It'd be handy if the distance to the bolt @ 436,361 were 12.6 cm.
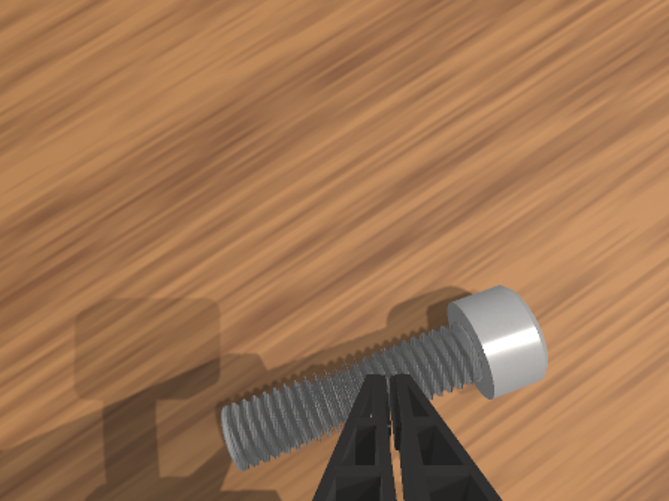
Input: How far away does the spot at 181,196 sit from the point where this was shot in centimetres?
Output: Approximately 17.7 cm
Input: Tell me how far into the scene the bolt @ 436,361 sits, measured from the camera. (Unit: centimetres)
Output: Approximately 15.3 cm
